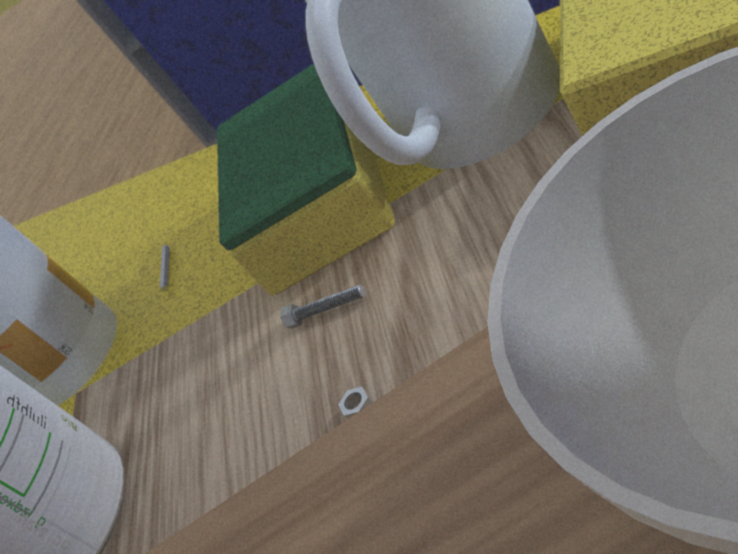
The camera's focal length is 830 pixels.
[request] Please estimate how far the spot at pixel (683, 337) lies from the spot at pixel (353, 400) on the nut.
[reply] approx. 0.11 m
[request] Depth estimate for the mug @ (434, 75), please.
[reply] approx. 0.292 m
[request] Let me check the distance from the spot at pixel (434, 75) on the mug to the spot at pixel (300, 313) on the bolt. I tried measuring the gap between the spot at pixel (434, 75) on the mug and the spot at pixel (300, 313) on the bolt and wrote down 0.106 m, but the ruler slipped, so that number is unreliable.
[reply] approx. 0.099 m
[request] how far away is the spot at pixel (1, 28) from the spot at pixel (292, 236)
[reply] approx. 5.904 m
